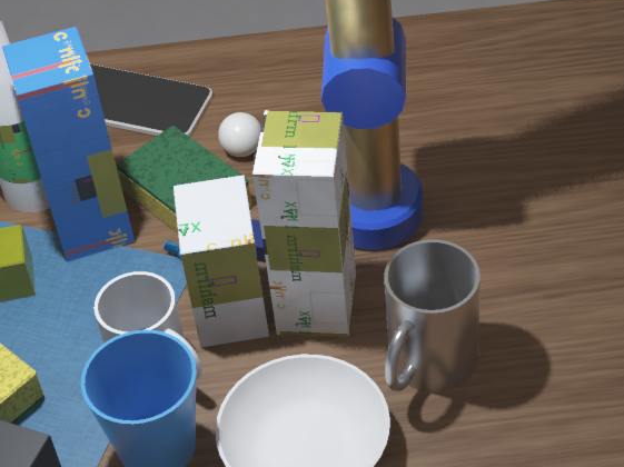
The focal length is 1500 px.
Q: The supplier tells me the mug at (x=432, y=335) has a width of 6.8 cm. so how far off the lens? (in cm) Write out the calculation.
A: Actual size ≈ 6.8 cm (from the question)
Endpoints: (387, 315), (478, 315)
Apparent size = 478 - 387 = 91 px
Depth = focal length * actual size / apparent size = 1500 * 6.8 / 91 = 112.1 cm
